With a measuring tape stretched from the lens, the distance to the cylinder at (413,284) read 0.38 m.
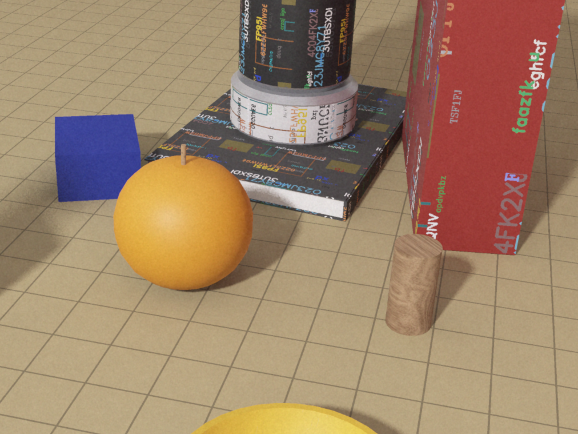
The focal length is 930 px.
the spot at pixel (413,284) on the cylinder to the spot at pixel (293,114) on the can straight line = 0.17 m
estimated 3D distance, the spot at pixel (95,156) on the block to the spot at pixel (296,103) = 0.11 m
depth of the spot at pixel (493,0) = 0.4 m
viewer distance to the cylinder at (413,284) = 0.38 m
